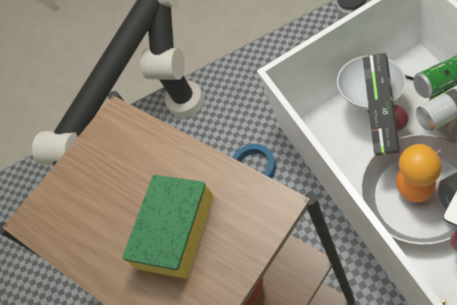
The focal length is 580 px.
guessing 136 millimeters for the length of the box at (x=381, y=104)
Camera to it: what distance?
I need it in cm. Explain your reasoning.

Physical span ≈ 20.0 cm
Endpoints: (374, 54), (387, 154)
Span in the image = sqrt((387 - 374)^2 + (154 - 54)^2) = 101 px
Distance = focal length * physical span / span in the image = 580 * 20.0 / 101 = 114.9 cm
